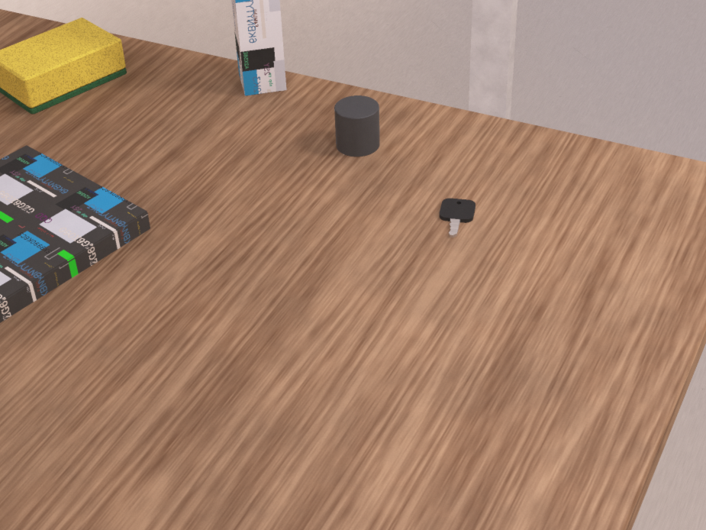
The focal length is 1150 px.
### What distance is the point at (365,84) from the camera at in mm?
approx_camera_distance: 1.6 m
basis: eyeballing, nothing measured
2708mm

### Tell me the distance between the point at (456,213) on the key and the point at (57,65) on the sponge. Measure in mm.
420mm

